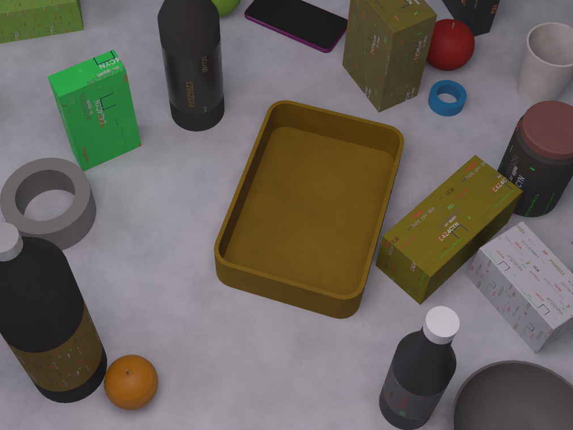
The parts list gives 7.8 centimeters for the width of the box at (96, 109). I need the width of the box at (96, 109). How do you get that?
Real size ≈ 7.8 cm (from the question)
So the width is 7.8 cm.
